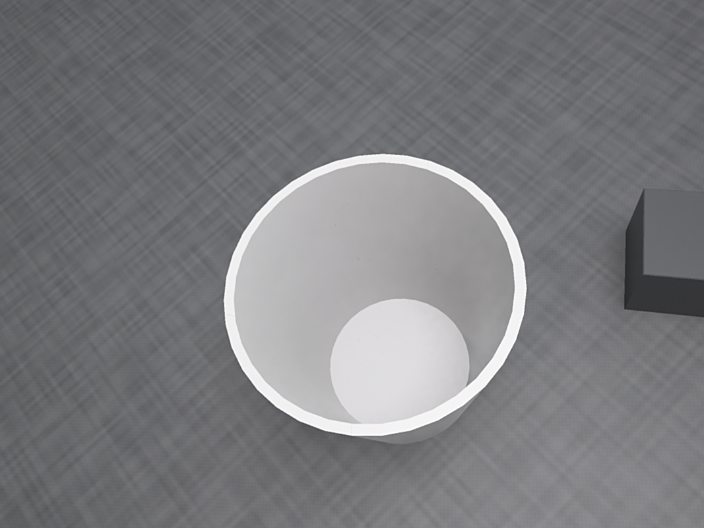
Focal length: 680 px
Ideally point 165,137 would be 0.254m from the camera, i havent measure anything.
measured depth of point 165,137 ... 0.344m.
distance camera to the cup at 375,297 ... 0.279m.
